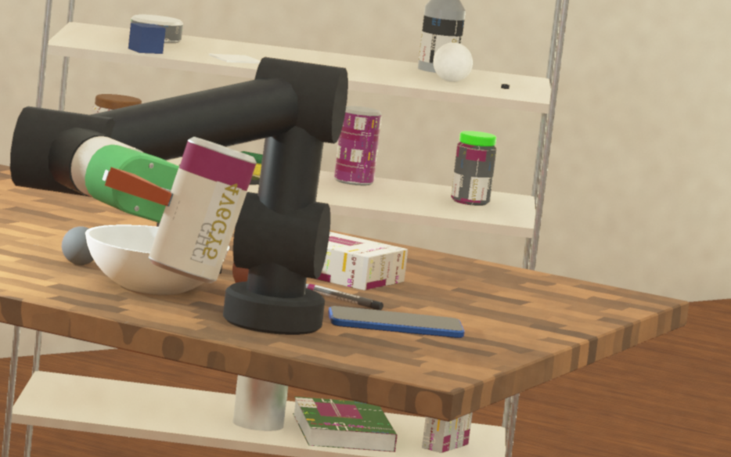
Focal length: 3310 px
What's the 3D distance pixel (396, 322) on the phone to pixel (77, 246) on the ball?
That's roughly 0.38 metres.
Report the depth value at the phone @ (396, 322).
Roughly 3.52 metres from the viewpoint.
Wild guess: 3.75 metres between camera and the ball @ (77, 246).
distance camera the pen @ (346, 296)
It's roughly 3.64 metres from the lens.
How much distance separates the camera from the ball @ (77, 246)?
About 3.65 metres.
